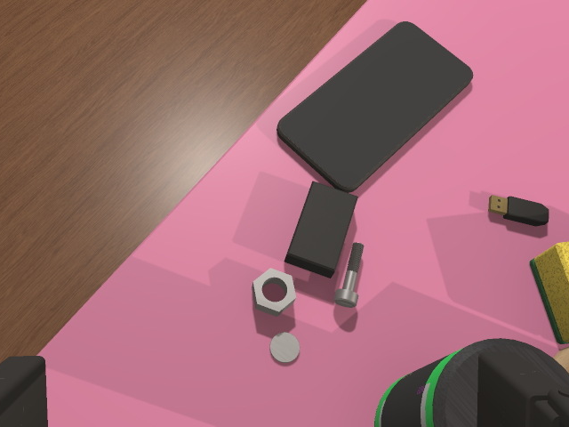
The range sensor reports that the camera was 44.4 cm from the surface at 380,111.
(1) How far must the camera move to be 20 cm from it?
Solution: 24.4 cm.
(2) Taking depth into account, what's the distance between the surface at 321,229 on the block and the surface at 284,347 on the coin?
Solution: 8.1 cm.
